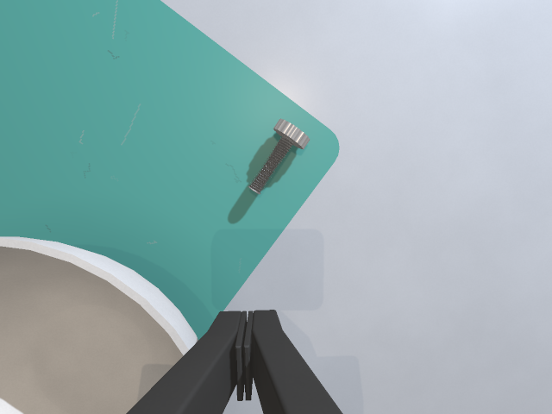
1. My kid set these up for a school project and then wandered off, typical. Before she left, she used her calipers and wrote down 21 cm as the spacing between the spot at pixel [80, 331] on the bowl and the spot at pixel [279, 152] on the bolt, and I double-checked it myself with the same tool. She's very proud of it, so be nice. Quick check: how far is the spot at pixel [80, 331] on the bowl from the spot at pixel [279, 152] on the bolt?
21 cm.
